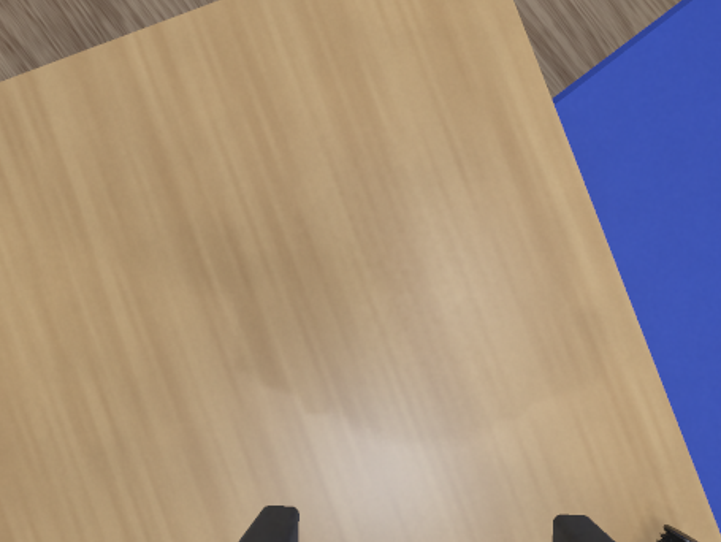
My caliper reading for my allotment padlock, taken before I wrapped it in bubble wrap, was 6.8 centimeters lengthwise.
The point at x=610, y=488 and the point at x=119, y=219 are 16 centimeters apart.
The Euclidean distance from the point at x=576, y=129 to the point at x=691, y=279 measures 5 centimeters.
